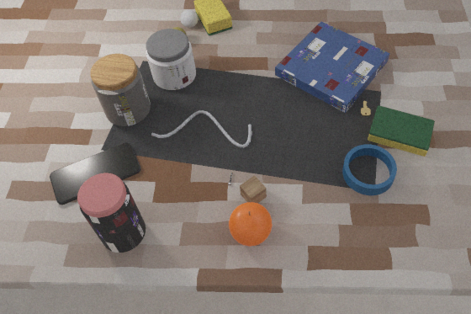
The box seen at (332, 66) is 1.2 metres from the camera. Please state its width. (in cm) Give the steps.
Depth: about 120.0 cm, as given
Edge pixels: (297, 45), (368, 83)
Apparent size = sqrt((368 - 297)^2 + (83 - 45)^2) = 81 px
Focal length: about 490 px
Actual size = depth * apparent size / focal length = 120.0 * 81 / 490 = 19.8 cm
